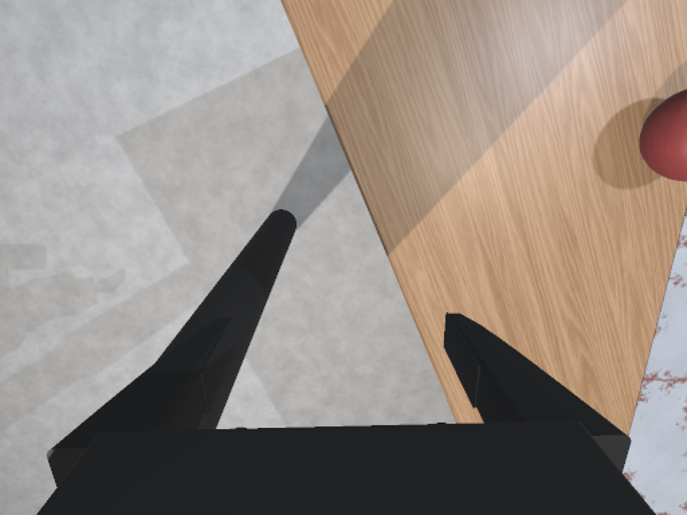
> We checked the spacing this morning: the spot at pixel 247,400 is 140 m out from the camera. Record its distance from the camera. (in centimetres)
Roughly 135.6 centimetres. The 140 m figure must have the wrong number or unit.
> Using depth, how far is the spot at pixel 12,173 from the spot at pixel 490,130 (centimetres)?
134 centimetres
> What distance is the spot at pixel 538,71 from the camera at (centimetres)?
25.1 centimetres
